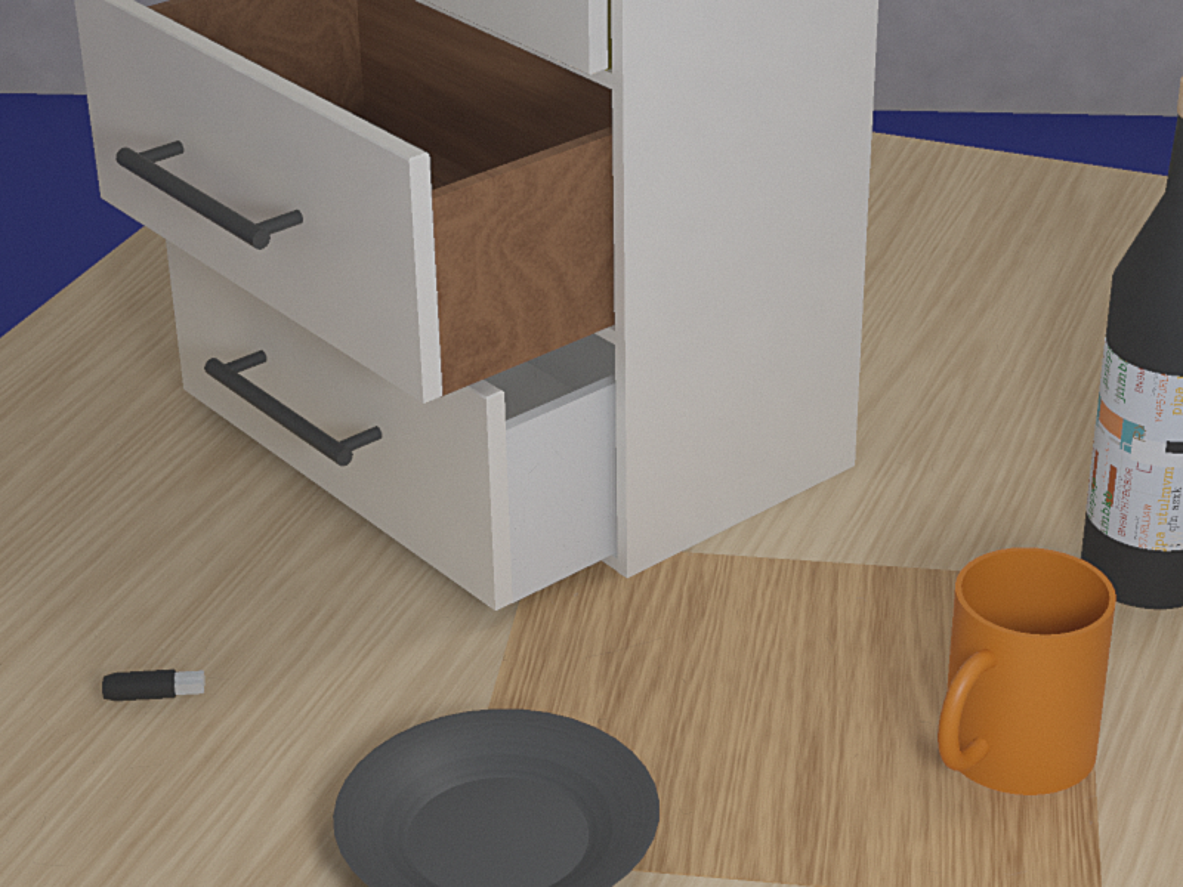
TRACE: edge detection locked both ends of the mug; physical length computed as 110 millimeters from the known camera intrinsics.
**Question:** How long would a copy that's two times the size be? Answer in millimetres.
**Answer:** 220 millimeters

